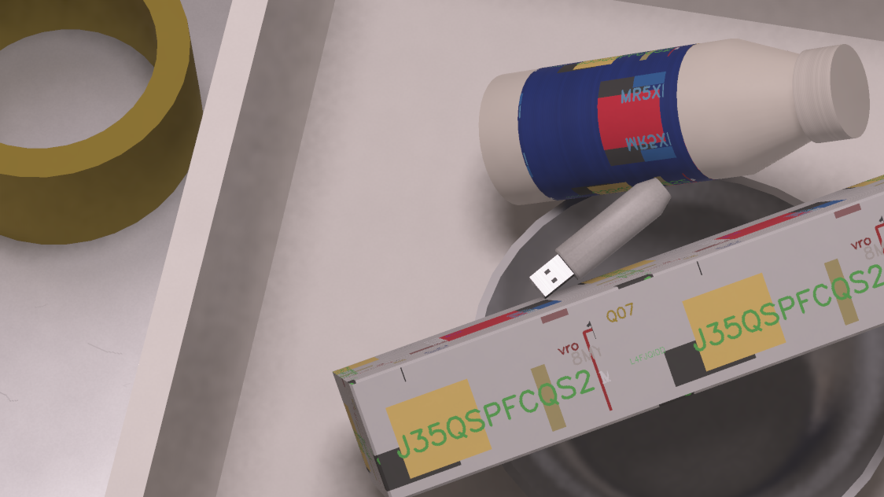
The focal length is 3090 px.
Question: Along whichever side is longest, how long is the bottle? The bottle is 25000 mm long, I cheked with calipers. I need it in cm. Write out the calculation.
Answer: 25000 mm can't be right, so I'll go by the picture.
Distance ≈ 100.1 cm
Edges: (479, 143), (868, 88)
Apparent span = √((868 − 479)² + (143 − 88)²) = 393 px
Real span = distance × apparent span ÷ focal length = 100.1 × 393 ÷ 3090 = 12.7 cm
